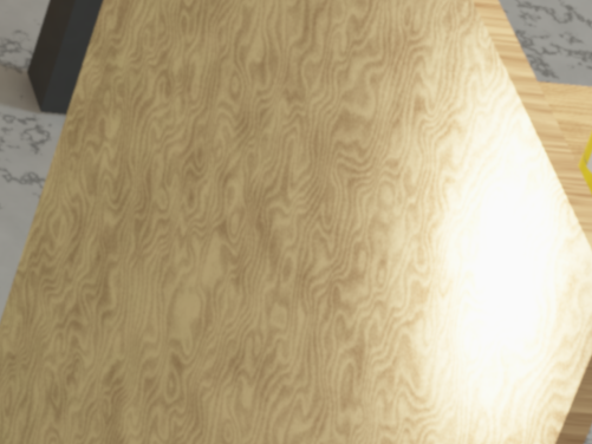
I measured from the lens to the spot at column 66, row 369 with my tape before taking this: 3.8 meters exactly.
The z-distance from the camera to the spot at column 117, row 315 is 3.7 meters.
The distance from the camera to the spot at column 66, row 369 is 3.8 meters.
